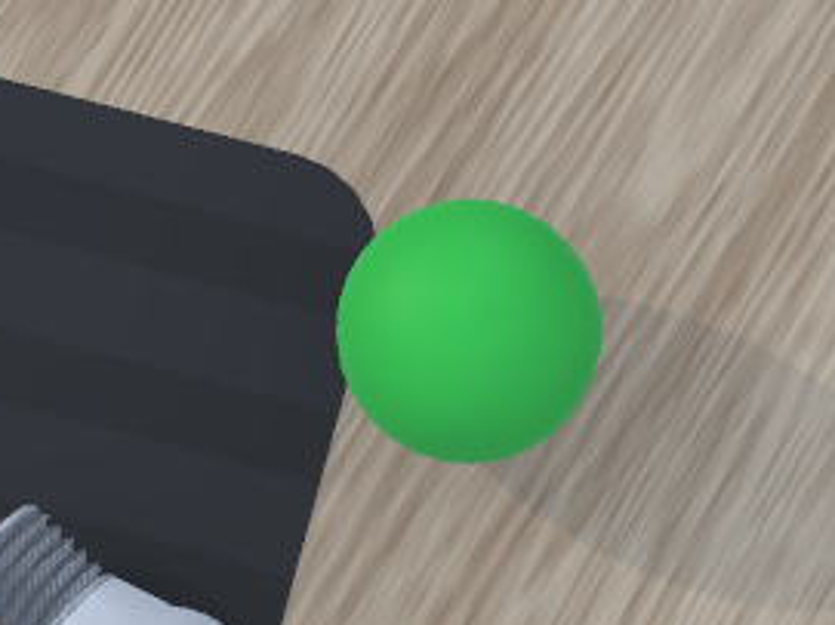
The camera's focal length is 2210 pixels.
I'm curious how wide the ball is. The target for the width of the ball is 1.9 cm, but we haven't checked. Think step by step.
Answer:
Distance from the camera ≈ 32.2 cm
Edges: (375, 424), (560, 239)
Size in the image = √((560 - 375)² + (424 - 239)²) = 262 px
Physical size = distance from the camera · size in the image / focal length = 32.2 · 262 / 2210 = 3.8 cm
